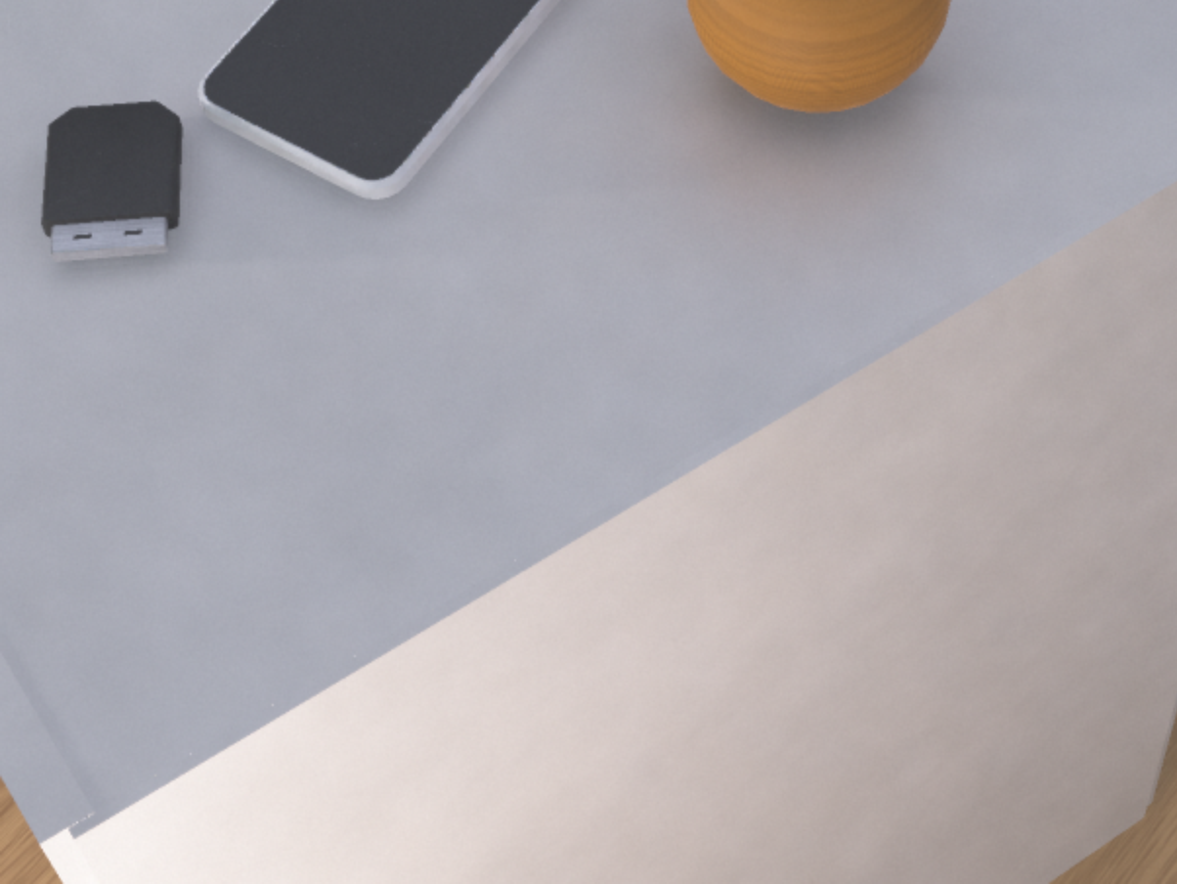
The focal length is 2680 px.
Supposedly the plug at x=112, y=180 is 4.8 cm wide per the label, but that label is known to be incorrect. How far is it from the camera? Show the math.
True span ≈ 3.8 cm
Opposite edges: (45, 181), (178, 181)
Apparent span = 178 - 45 = 133 px
Distance = focal length · true span / apparent span = 2680 · 3.8 / 133 = 76.6 cm
